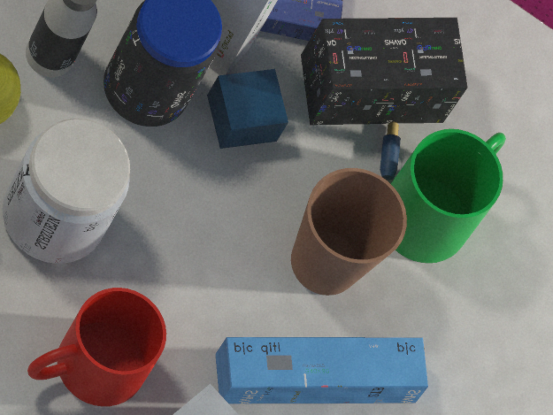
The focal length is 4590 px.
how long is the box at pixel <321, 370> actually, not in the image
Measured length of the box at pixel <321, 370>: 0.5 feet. 0.5 feet
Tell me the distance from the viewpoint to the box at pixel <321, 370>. 10.8 feet
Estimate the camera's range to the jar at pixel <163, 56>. 10.8 feet
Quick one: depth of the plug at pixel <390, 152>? 11.2 feet
